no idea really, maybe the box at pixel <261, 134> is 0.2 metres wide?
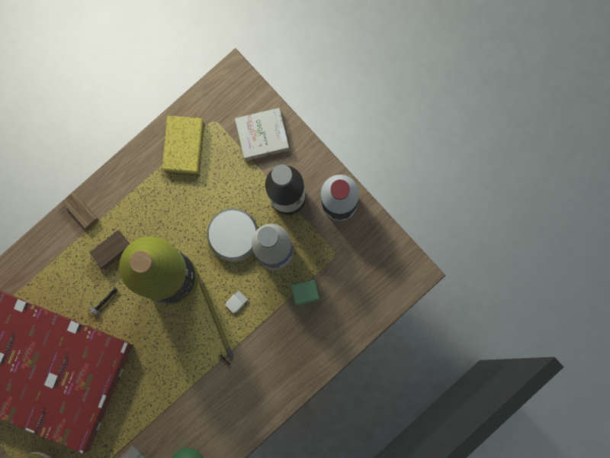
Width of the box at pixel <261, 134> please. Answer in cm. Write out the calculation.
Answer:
Depth ≈ 190.5 cm
Endpoints: (239, 139), (284, 129)
Size in pixels = √((284 − 239)² + (139 − 129)²) = 46 px
Focal length ≈ 1150 px
Physical size = depth × size in pixels / focal length = 190.5 × 46 / 1150 = 7.6 cm
